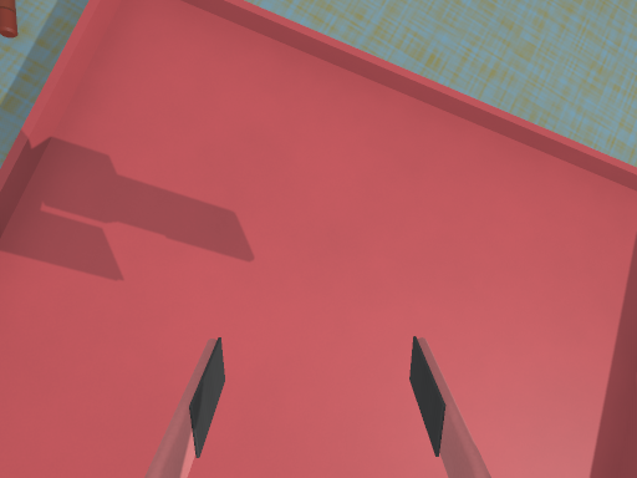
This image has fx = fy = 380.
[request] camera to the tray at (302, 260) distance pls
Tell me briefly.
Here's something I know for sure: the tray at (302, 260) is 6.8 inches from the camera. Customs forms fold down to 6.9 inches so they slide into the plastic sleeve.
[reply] According to the information above, 6.8 inches.
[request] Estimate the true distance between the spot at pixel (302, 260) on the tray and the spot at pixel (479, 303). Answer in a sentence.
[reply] I get 3.4 inches.
